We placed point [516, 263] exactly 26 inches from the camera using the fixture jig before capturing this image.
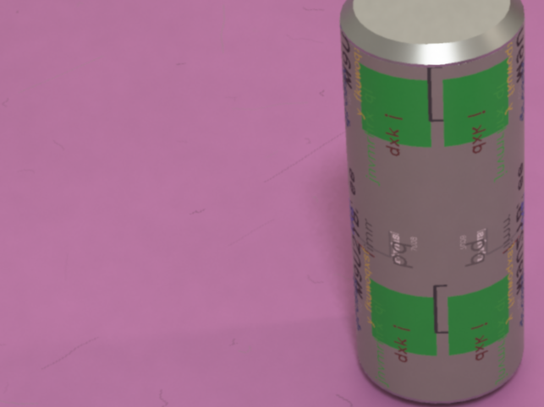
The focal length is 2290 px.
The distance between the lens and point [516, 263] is 26 inches.
